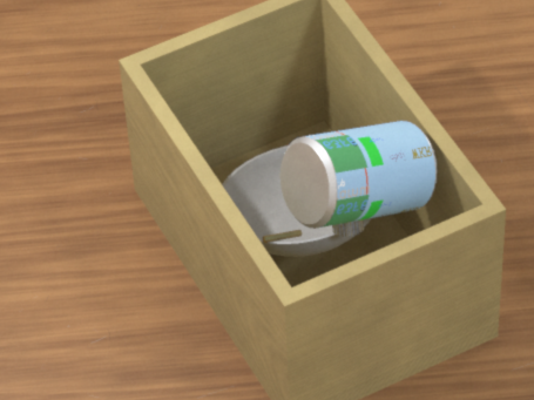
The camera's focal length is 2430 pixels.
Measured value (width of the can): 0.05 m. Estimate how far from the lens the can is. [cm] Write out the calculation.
True span = 5.0 cm (as stated)
Edges: (350, 129), (367, 219)
Span in pixels = √((367 − 350)² + (219 − 129)²) = 92 px
Distance = focal length × true span ÷ span in pixels = 2430 × 5.0 ÷ 92 = 132.1 cm
